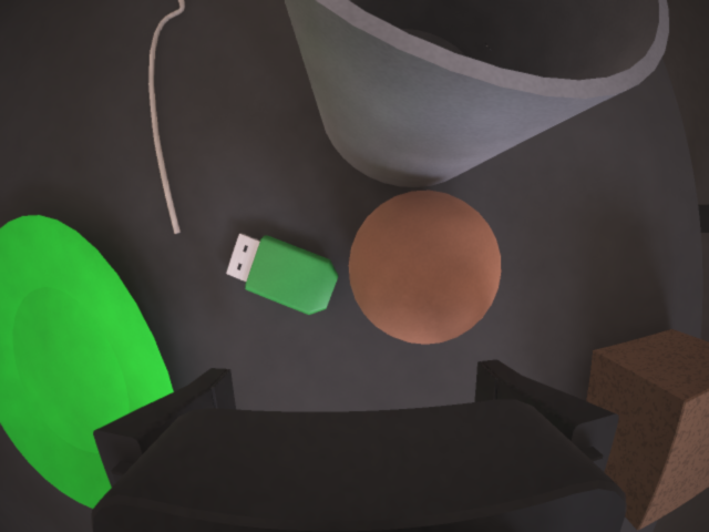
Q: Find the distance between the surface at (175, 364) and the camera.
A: 164 millimeters
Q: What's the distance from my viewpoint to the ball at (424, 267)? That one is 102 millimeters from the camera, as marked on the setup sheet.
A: 102 millimeters
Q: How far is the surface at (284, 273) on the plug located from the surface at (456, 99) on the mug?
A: 114 millimeters
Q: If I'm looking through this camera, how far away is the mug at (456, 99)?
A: 49 millimeters
